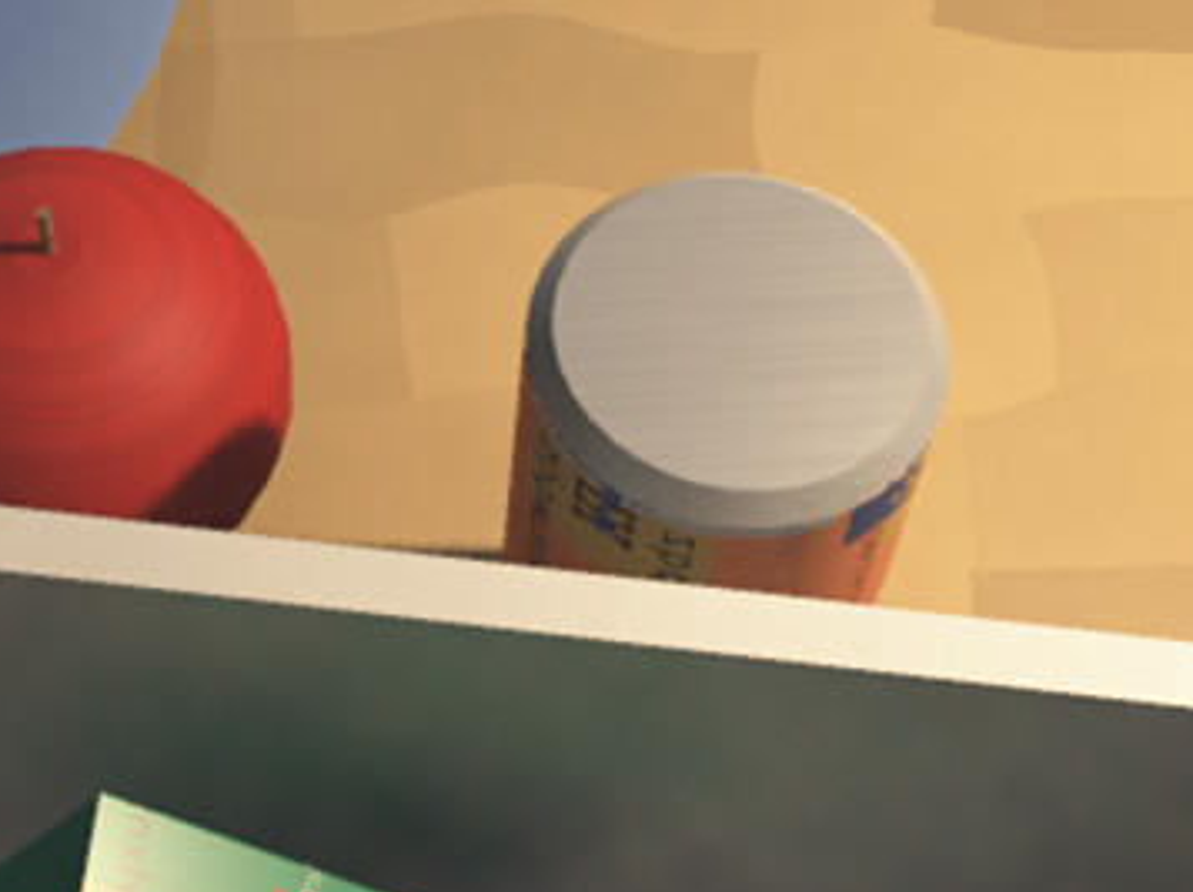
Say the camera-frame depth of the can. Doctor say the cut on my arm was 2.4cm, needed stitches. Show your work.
Real size ≈ 6.4 cm
Opposite edges: (524, 357), (942, 405)
Apparent size = √((942 − 524)² + (405 − 357)²) = 421 px
Focal length ≈ 2840 px
Depth = focal length × real size / apparent size = 2840 × 6.4 / 421 = 43.2 cm
